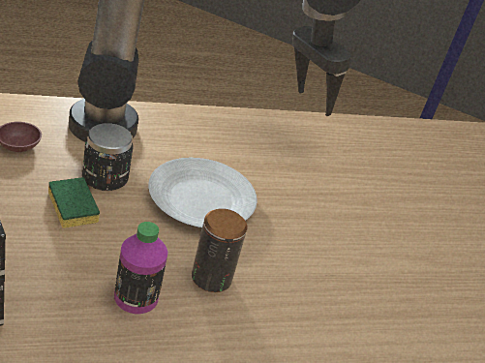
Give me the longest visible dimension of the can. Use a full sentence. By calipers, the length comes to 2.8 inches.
The longest visible dimension of the can is 2.8 inches.

